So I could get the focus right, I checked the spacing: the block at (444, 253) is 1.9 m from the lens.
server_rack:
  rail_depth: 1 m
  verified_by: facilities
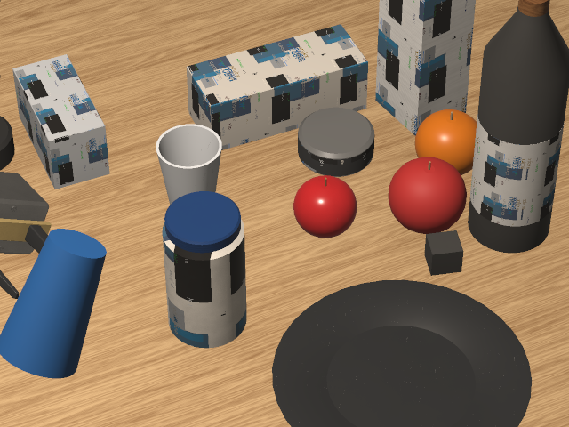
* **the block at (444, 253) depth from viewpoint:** 1.9 m
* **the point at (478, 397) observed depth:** 1.8 m
